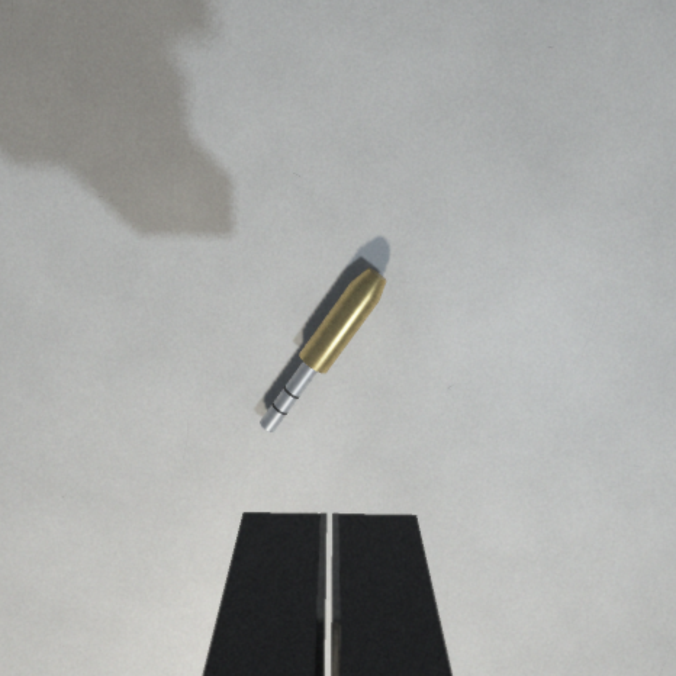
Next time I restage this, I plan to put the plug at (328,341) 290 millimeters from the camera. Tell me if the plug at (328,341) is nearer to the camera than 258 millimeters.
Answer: yes
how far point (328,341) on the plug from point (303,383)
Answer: 18 millimeters
